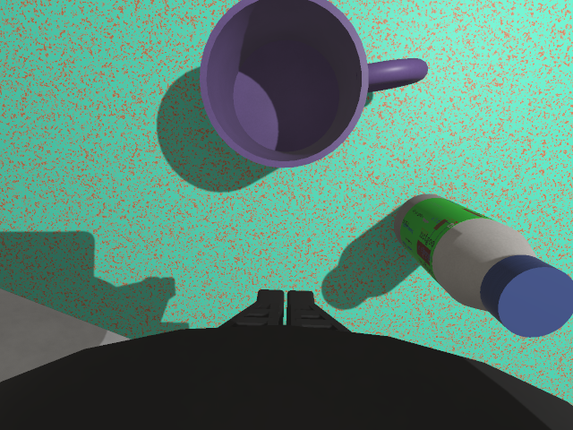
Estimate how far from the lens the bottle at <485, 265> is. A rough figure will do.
15 centimetres.

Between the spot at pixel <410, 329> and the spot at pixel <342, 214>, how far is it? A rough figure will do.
11 centimetres.

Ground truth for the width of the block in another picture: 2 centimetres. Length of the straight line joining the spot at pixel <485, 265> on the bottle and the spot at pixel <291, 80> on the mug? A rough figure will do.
15 centimetres.

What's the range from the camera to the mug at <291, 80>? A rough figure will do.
22 centimetres.

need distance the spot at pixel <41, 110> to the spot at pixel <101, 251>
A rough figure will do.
10 centimetres.

